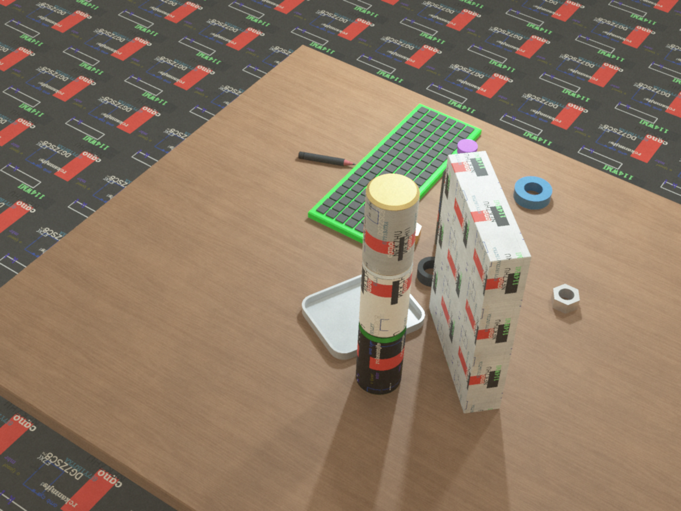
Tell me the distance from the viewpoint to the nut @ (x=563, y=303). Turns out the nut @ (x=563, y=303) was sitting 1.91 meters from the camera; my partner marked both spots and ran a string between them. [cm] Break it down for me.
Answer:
Depth = 191.0 cm (from the question)
No estimate is needed, so the answer is 191.0 cm.
